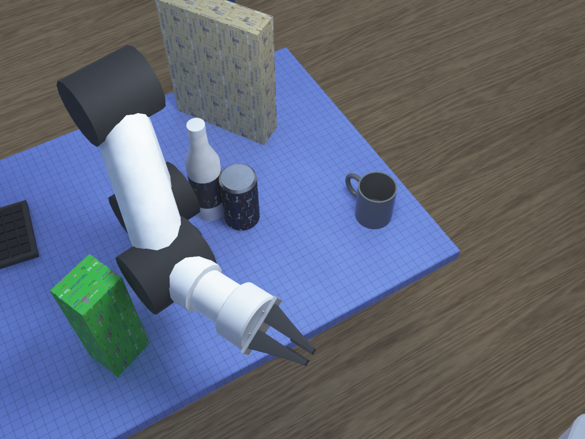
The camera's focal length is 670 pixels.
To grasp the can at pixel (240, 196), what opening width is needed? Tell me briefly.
About 64 millimeters across.
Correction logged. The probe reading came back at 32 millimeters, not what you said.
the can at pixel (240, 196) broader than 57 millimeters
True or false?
false
